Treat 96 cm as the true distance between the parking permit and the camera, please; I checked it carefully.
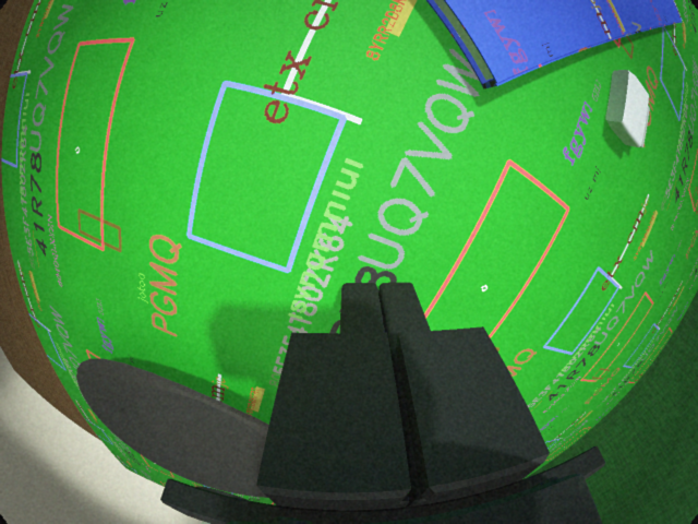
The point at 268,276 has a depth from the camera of 9.6 cm.
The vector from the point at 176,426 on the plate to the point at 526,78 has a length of 28.4 cm.
